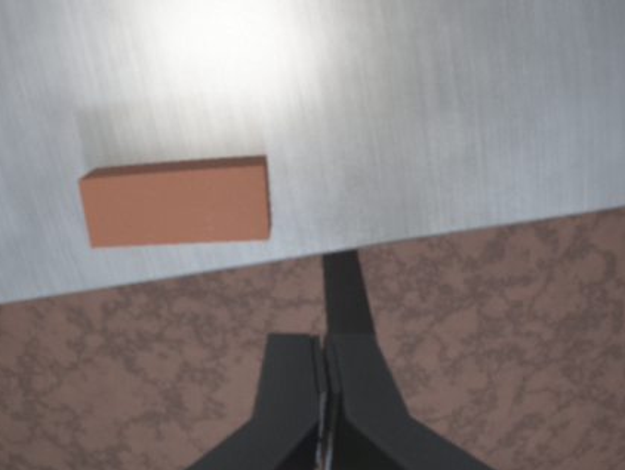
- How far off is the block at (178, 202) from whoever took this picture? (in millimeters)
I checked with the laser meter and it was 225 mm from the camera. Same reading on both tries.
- 225 mm
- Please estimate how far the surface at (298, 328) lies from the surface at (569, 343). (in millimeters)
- 917 mm
